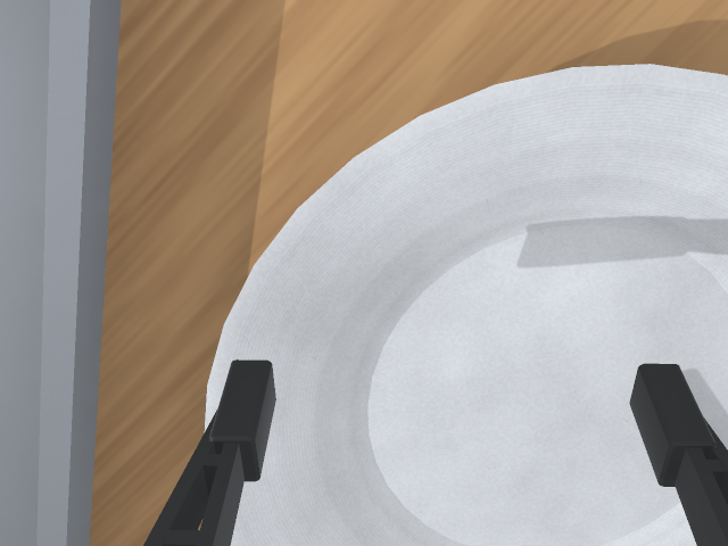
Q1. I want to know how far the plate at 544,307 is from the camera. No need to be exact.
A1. Approximately 18 centimetres.

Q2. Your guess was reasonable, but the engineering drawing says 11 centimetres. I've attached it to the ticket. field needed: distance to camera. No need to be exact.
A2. It's 11 centimetres.

